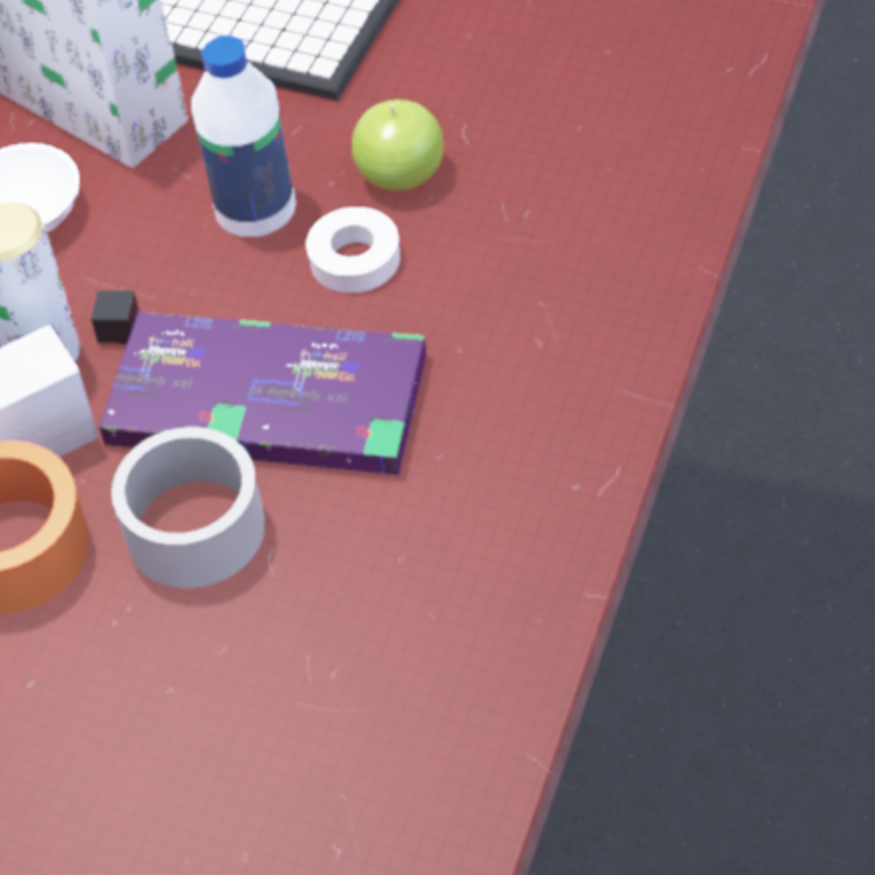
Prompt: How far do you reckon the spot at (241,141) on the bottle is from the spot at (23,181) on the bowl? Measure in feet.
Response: 0.7 feet

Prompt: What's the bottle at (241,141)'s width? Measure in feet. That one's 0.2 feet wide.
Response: 0.2 feet

